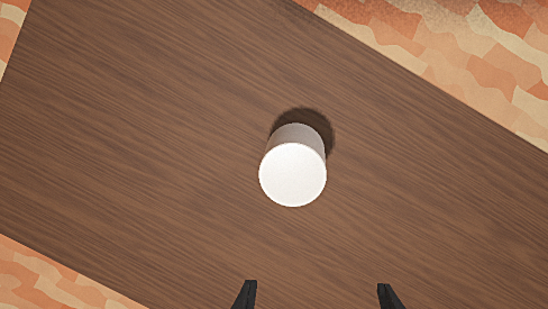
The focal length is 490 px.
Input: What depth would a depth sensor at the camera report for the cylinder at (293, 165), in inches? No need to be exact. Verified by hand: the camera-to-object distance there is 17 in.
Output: 17 in
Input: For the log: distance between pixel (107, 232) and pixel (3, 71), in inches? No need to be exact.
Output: Approximately 8 in
